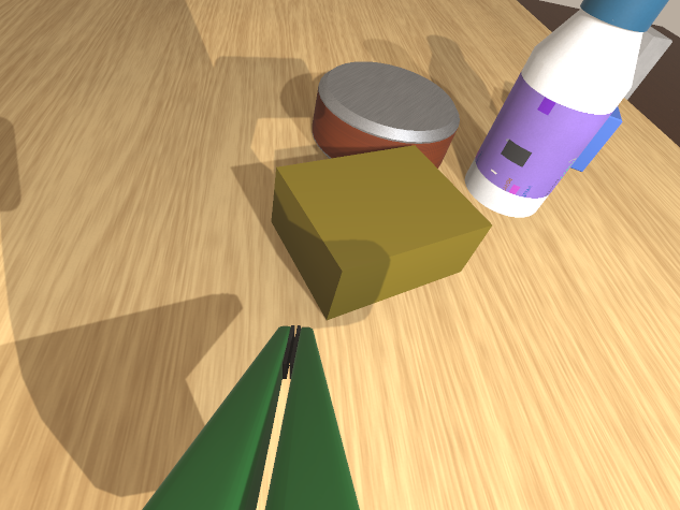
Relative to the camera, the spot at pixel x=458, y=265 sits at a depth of 0.187 meters.
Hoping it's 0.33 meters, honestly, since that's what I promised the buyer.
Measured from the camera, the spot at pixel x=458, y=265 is 0.187 meters away.
